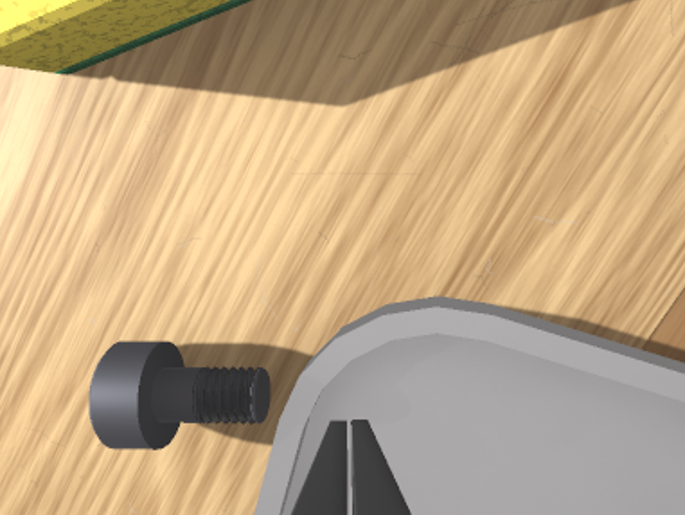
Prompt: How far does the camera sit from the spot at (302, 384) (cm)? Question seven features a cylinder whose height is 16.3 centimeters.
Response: Approximately 18.2 centimeters.

